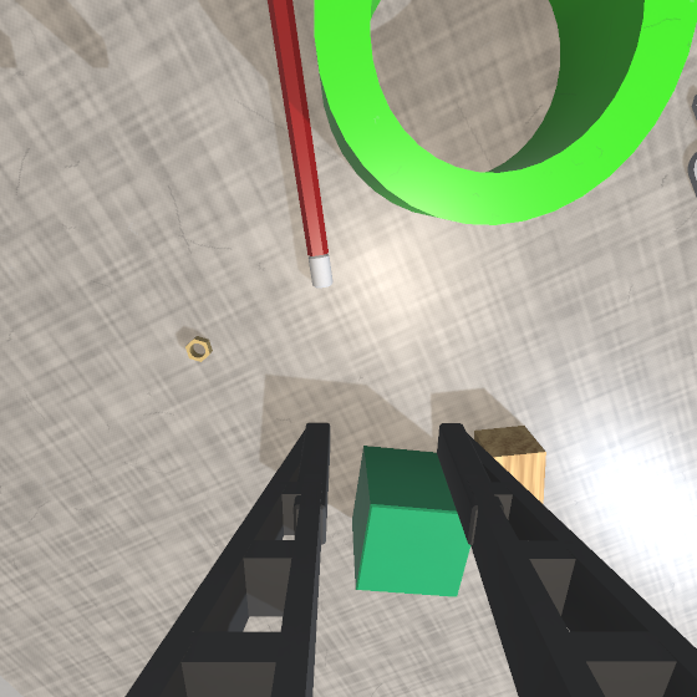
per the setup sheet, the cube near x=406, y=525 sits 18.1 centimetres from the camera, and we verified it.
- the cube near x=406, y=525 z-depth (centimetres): 18.1
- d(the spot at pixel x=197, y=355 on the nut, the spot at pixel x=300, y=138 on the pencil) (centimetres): 10.2
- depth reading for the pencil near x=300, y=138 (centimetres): 16.6
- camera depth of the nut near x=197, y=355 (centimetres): 19.9
